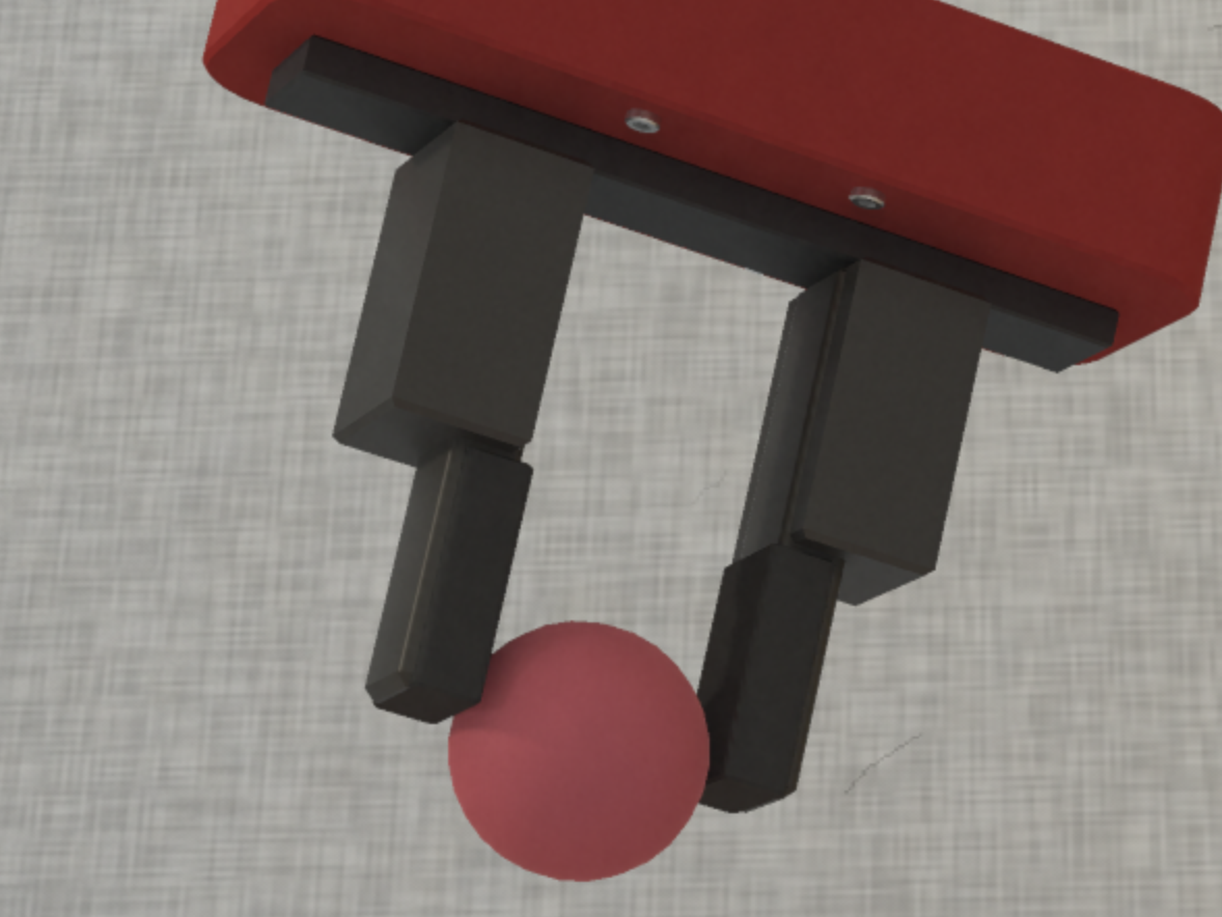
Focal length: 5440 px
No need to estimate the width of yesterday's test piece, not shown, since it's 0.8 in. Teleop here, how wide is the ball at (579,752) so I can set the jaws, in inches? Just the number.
1.3
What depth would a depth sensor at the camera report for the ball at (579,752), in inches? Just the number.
28.6
